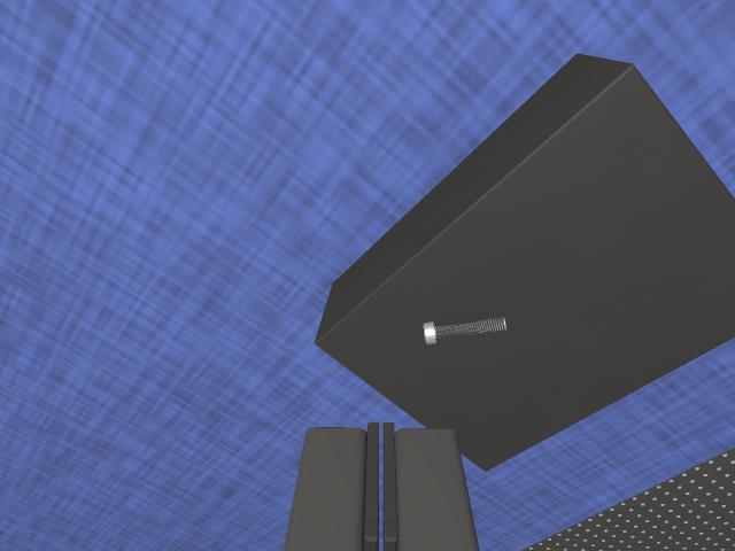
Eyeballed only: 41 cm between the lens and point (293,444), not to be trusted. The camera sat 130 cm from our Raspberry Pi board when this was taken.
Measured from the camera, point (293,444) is 32.6 cm away.
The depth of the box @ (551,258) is 17.2 cm.
